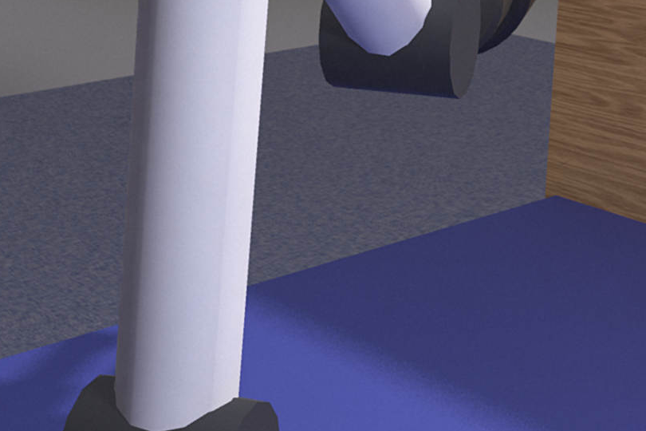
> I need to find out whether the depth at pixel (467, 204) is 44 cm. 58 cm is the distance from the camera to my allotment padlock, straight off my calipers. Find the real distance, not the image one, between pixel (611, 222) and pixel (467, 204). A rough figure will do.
297 cm.
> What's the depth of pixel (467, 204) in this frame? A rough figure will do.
407 cm.
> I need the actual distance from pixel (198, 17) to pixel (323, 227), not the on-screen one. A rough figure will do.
344 cm.
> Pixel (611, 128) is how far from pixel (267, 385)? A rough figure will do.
43 cm.
